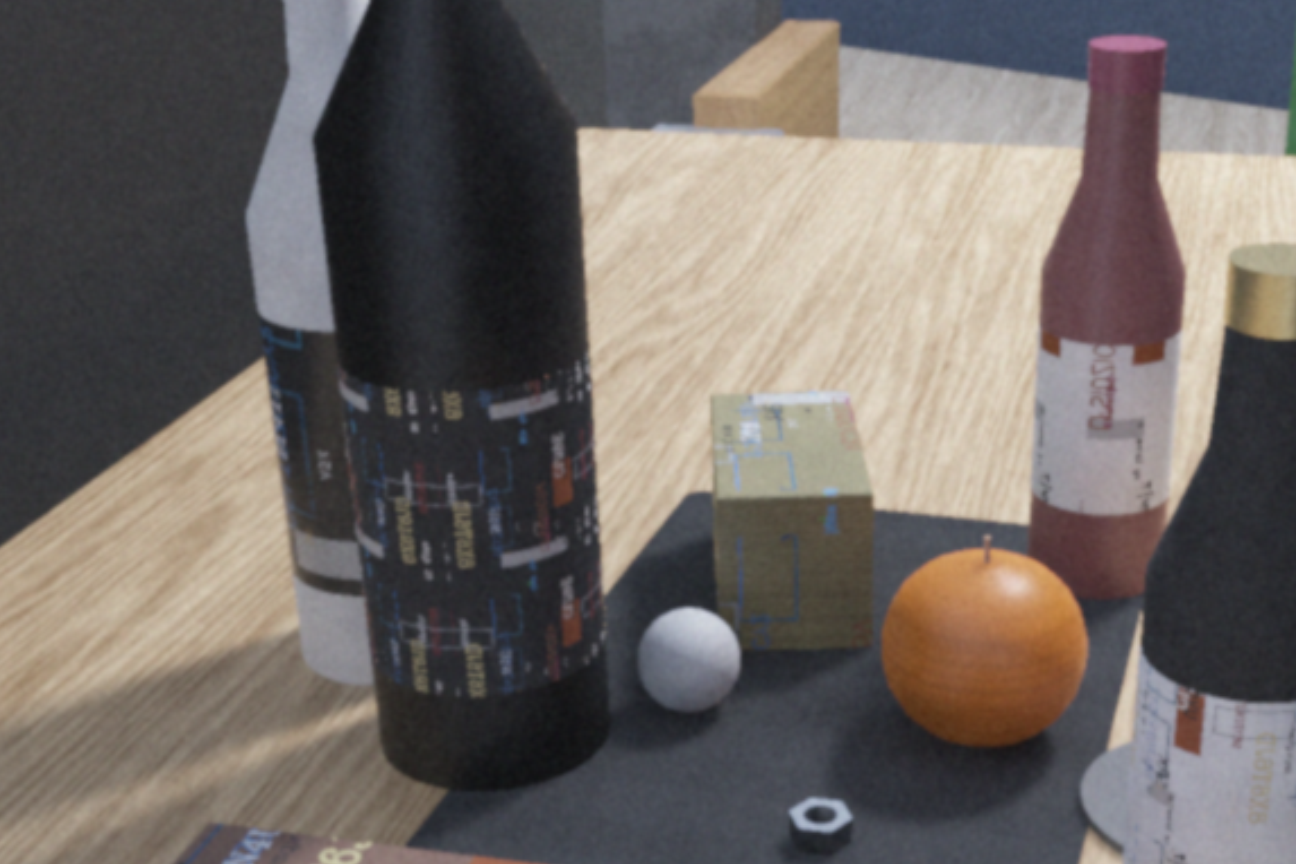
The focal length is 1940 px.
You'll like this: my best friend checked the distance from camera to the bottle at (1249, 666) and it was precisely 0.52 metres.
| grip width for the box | 0.063 metres. |
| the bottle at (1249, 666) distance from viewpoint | 0.52 metres. |
